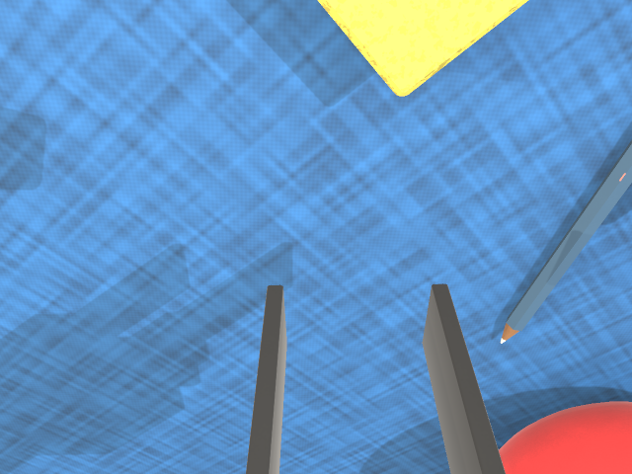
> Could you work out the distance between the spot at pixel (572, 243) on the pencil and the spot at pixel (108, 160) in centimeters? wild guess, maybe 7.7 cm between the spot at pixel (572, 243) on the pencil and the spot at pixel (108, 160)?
18.3 cm.
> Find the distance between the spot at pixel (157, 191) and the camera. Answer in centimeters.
19.6 cm.
